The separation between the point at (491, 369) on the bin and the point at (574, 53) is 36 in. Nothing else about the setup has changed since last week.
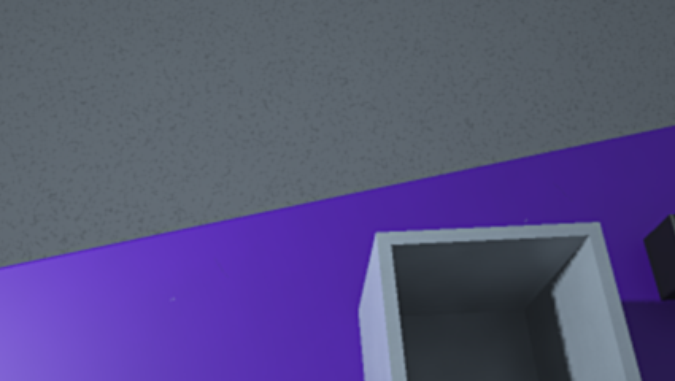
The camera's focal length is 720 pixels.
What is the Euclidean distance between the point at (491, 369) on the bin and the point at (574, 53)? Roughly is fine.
36 in
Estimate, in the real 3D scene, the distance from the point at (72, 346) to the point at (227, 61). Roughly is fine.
around 33 in
